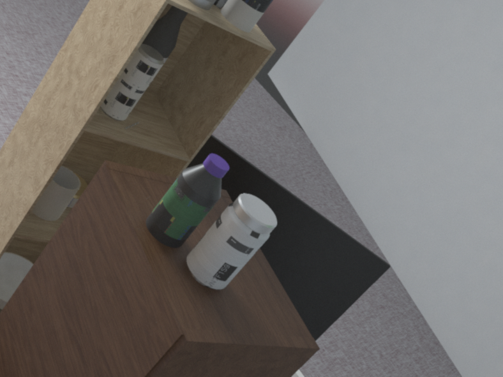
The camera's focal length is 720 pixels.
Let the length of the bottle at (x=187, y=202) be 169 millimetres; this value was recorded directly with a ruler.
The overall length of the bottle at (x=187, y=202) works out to 169 millimetres.
